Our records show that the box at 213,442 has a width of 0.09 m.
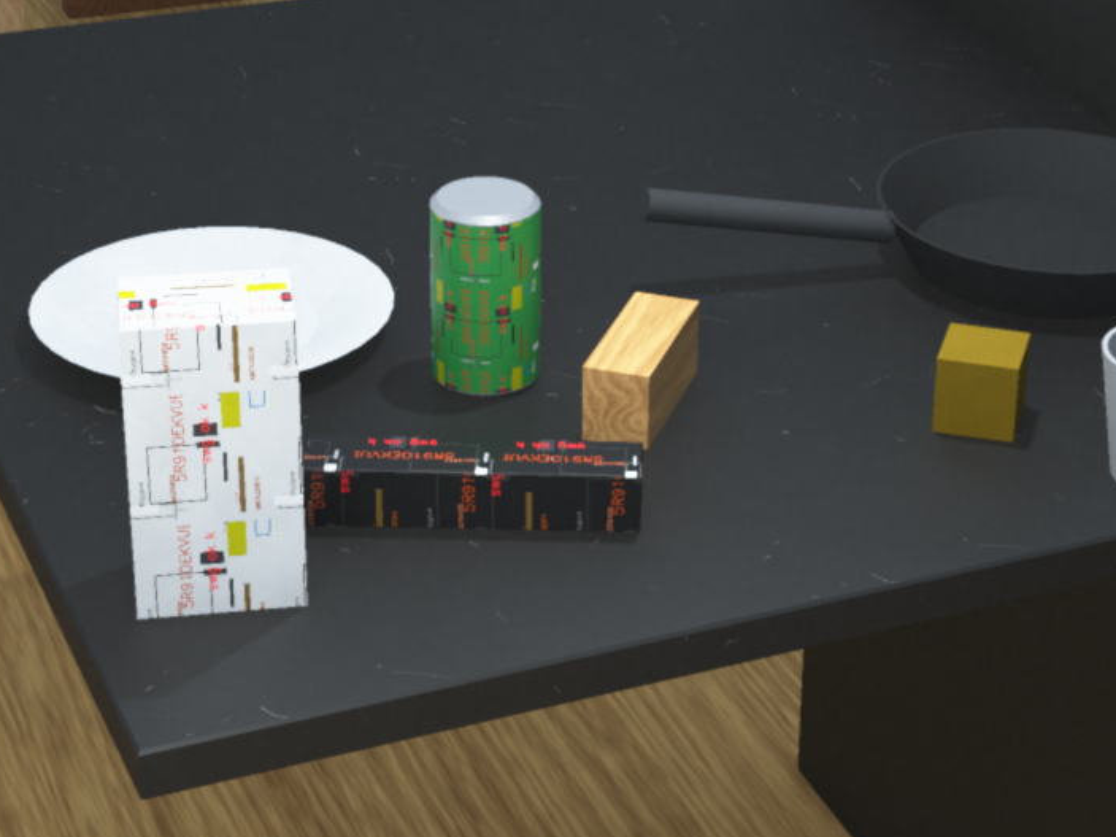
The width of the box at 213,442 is 0.09 m.
